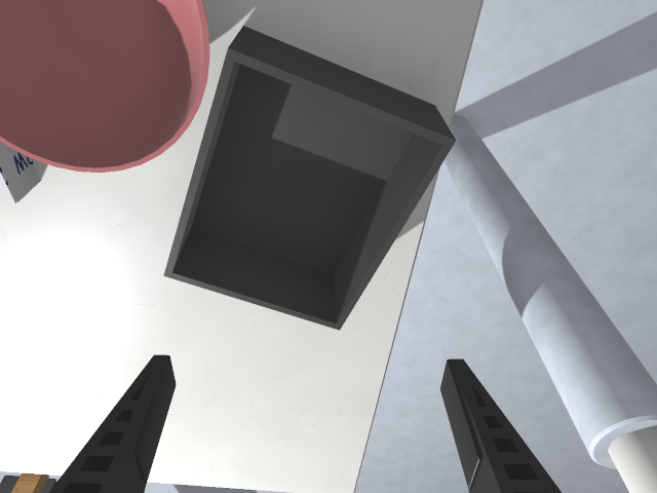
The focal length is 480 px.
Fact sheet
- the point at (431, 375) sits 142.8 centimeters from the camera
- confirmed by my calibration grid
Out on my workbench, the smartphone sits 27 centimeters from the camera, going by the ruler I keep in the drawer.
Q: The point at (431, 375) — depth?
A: 142.8 centimeters
